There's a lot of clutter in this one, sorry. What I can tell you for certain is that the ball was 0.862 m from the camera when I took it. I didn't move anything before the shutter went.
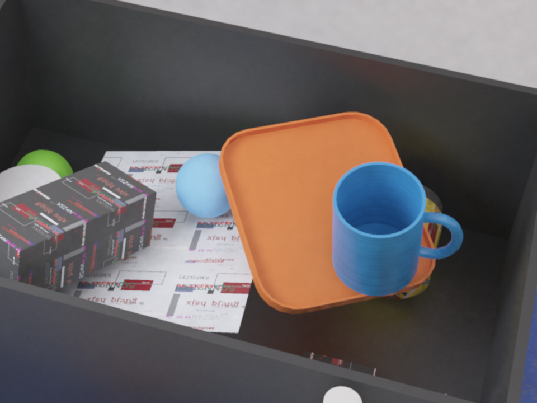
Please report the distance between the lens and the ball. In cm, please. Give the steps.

Distance = 86.2 cm (your figure)
Answer: 86.2 cm
